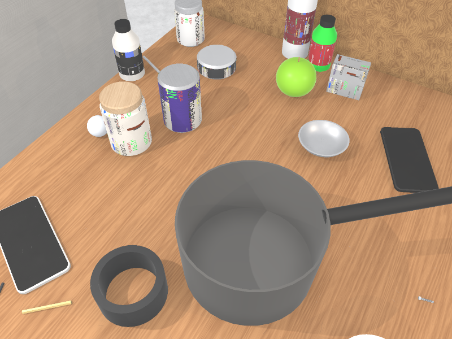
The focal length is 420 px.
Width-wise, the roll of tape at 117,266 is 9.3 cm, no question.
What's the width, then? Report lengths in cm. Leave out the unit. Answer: 9.3
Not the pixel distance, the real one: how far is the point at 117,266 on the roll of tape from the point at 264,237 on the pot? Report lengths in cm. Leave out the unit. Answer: 22.2
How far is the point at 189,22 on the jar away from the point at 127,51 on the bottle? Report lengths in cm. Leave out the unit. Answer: 16.6
